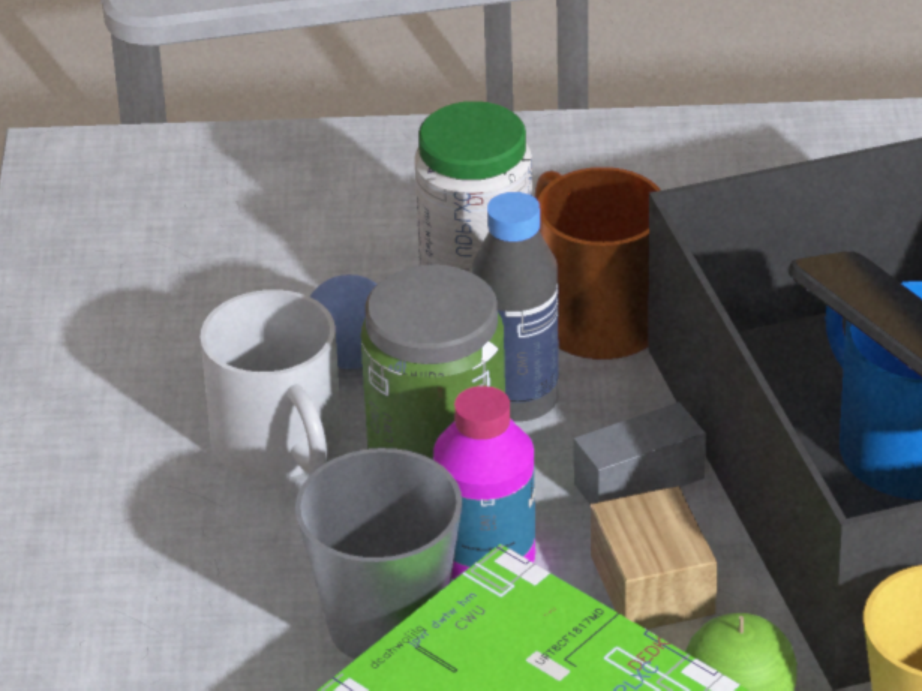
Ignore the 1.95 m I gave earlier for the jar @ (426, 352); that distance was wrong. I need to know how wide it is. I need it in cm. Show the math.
Depth ≈ 183.4 cm
Endpoints: (363, 365), (503, 359)
Size in pixels = √((503 - 363)² + (365 - 359)²) = 140 px
Focal length ≈ 3260 px
Actual size = depth × size in pixels / focal length = 183.4 × 140 / 3260 = 7.9 cm
